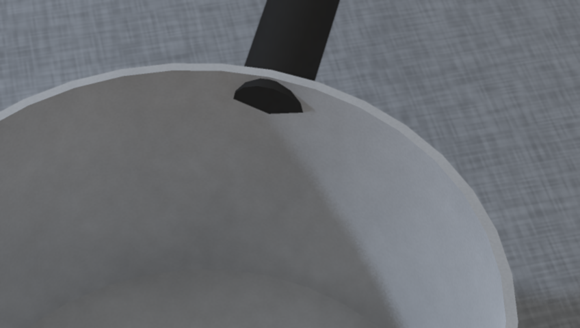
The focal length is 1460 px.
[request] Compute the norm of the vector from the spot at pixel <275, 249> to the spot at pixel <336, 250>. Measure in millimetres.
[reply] Roughly 24mm.
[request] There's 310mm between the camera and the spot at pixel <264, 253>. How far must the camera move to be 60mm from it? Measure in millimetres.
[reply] That would be 250mm.
